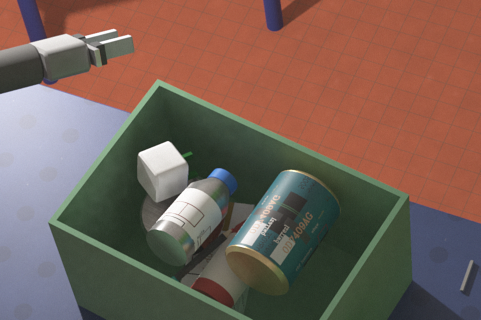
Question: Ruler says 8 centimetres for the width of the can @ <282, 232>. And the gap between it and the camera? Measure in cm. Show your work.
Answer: Actual size ~ 8.0 cm (given)
Opposite edges: (253, 211), (313, 253)
Apparent size = sqrt((313 - 253)**2 + (253 - 211)**2) = 73 px
Focal length ~ 1810 px
Depth = focal length * actual size / apparent size = 1810 * 8.0 / 73 = 198.4 cm
